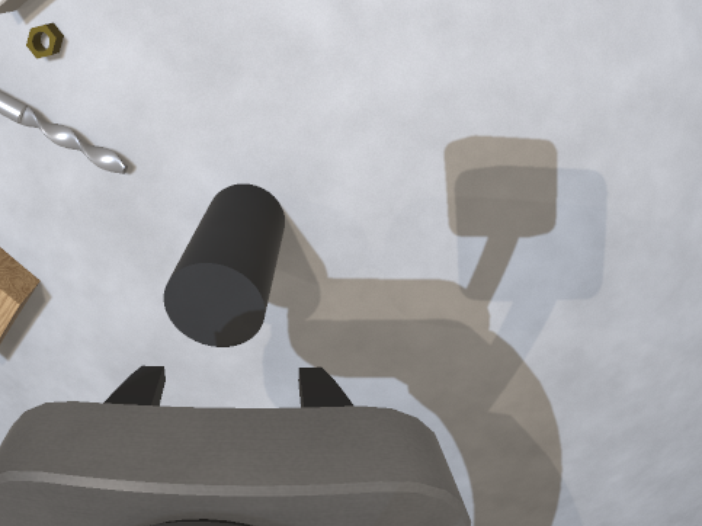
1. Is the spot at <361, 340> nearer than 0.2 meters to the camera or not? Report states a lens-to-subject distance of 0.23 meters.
No.
